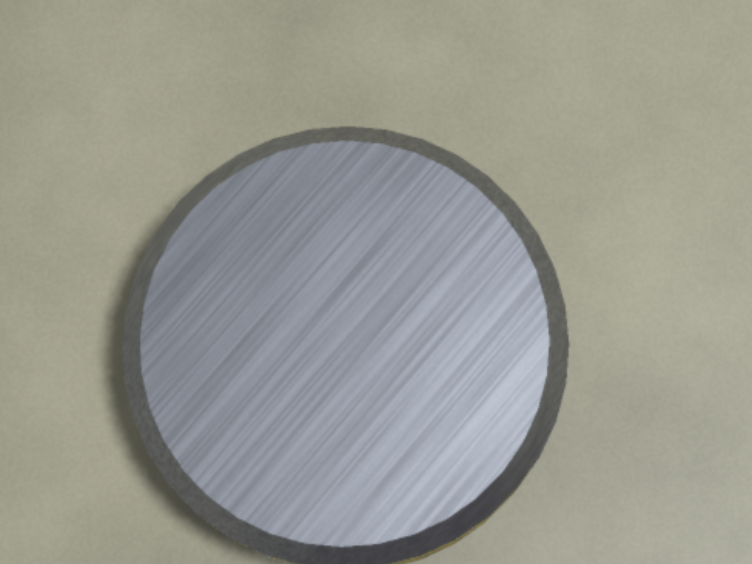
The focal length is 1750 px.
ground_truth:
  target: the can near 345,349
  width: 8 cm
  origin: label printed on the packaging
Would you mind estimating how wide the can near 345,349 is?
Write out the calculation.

True size ≈ 8.0 cm (from the question)
Answer: 8.0 cm
